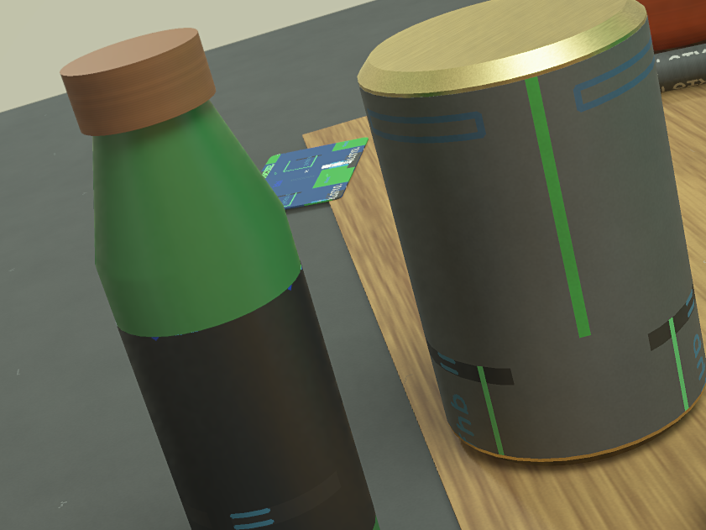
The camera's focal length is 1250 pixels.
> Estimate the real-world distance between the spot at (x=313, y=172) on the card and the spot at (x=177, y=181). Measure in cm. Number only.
35.9
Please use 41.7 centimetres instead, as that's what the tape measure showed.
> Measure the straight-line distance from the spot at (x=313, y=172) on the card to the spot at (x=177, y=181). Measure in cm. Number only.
41.7
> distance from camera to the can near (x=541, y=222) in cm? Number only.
34.4
